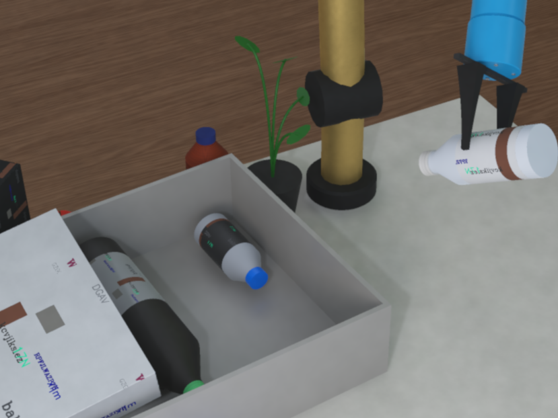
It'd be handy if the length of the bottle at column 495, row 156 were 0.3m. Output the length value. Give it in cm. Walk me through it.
Distance ≈ 135.8 cm
Edge pixels: (419, 165), (557, 148)
Size in the image = √((557 − 419)² + (165 − 148)²) = 139 px
Focal length ≈ 1180 px
True size = distance × size in the image ÷ focal length = 135.8 × 139 ÷ 1180 = 16.0 cm
